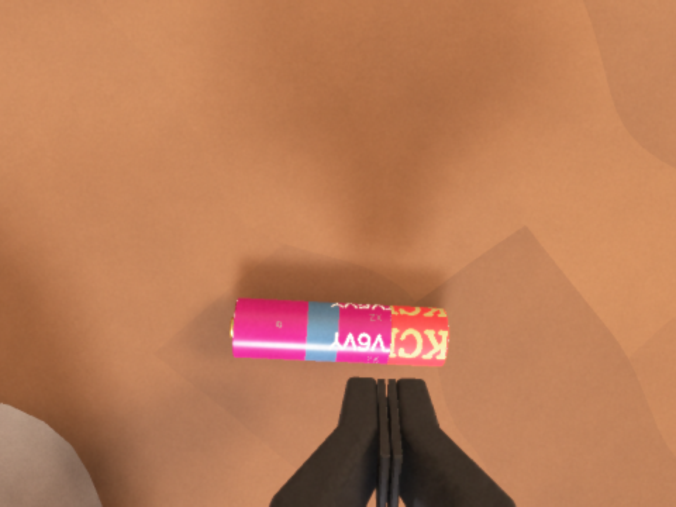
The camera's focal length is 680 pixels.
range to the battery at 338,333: 205 mm.
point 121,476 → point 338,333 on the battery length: 97 mm.
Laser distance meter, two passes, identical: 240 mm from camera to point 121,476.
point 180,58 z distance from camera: 197 mm.
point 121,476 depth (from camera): 240 mm.
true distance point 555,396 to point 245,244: 119 mm.
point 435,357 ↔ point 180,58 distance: 116 mm.
